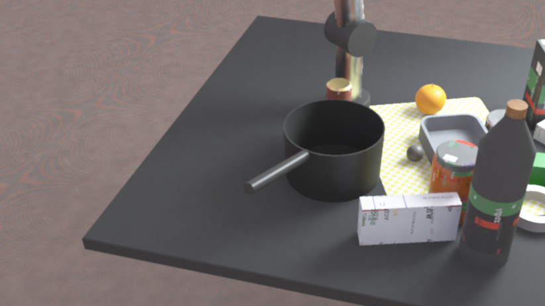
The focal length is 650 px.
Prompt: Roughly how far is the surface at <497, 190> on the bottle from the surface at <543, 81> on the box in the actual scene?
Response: 48 cm

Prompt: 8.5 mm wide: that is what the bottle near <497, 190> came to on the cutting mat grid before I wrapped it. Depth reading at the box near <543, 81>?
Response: 139.1 cm

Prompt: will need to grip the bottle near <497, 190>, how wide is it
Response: 8.5 mm can't be right. It looks like about 8.5 cm.

